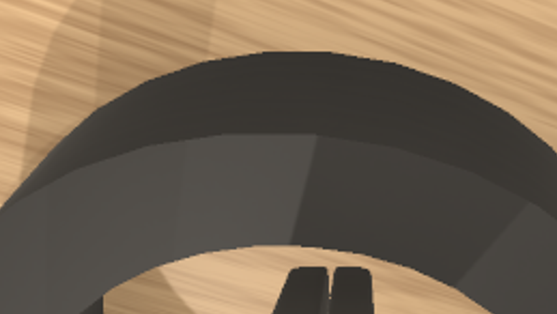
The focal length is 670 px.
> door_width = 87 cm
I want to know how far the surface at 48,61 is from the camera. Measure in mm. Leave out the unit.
104
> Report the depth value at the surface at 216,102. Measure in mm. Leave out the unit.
86
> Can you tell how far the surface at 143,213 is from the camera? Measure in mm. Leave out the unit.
85
